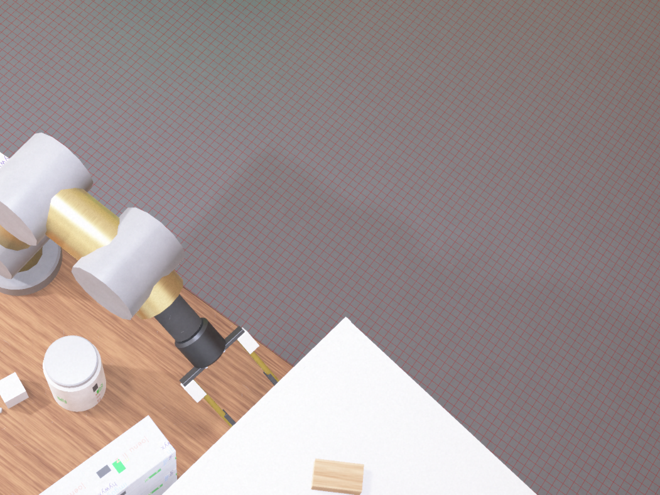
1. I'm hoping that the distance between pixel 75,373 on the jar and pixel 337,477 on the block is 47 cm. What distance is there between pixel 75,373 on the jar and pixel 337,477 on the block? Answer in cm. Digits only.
57.1
